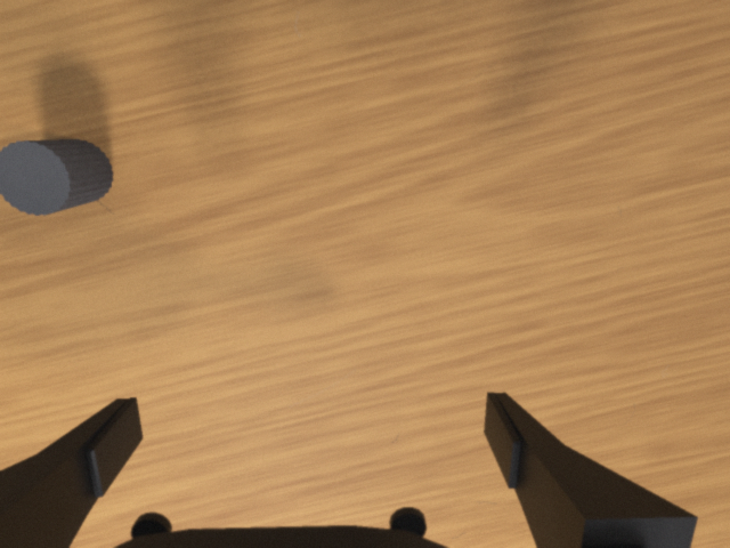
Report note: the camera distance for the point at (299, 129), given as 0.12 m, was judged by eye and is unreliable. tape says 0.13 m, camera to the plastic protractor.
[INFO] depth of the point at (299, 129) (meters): 0.166
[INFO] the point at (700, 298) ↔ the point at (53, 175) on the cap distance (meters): 0.244
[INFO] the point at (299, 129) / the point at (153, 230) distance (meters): 0.066
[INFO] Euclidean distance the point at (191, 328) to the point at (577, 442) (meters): 0.179
